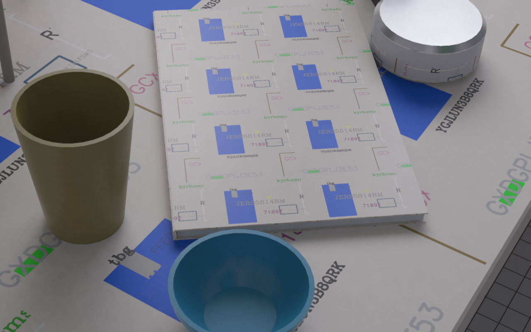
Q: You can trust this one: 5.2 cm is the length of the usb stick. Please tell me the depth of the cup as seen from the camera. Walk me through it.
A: Actual size ≈ 10.5 cm
Endpoints: (59, 70), (114, 233)
Size in pixels = √((114 − 59)² + (233 − 70)²) = 172 px
Focal length ≈ 990 px
Distance = focal length × actual size ÷ size in pixels = 990 × 10.5 ÷ 172 = 60.4 cm
